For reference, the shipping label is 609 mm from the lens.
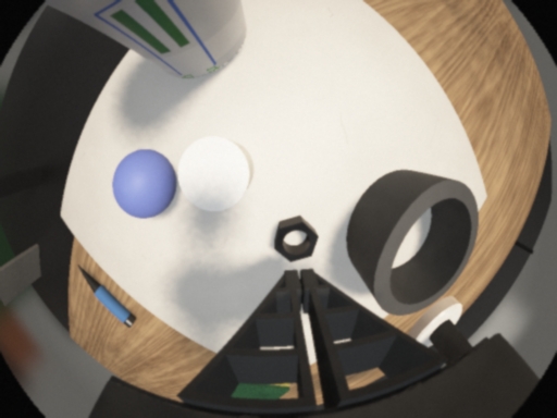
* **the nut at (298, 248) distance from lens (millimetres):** 130
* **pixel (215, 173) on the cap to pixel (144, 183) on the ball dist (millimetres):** 39
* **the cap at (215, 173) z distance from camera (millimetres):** 94
